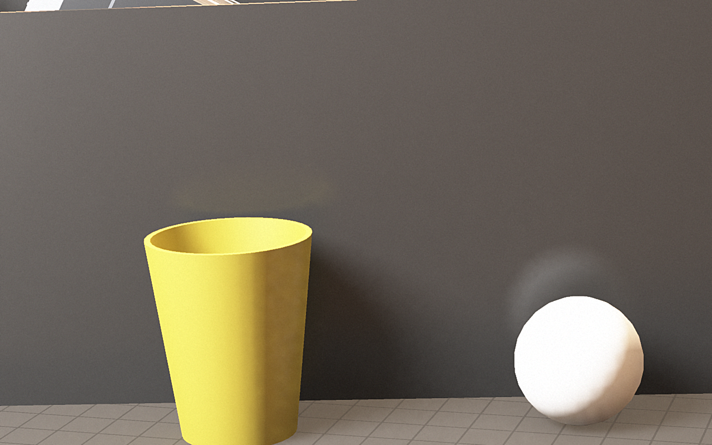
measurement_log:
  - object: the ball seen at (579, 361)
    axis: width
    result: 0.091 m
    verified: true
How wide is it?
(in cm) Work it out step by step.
Real span = 9.1 cm (your figure)
So the width is 9.1 cm.
